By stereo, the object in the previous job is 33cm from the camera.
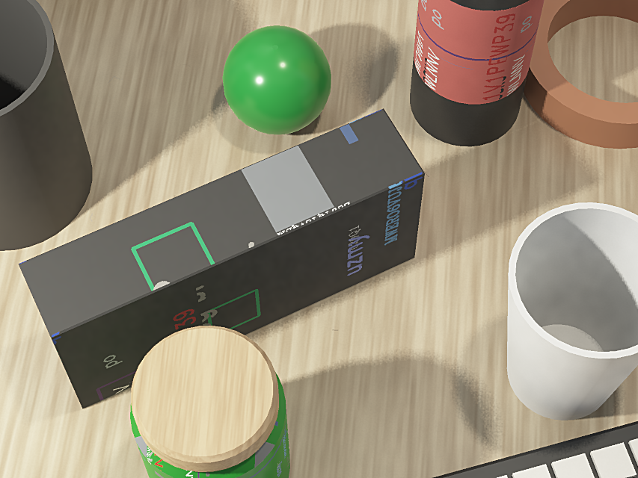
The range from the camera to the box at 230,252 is 59cm.
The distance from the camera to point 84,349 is 59cm.
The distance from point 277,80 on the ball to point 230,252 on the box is 12cm.
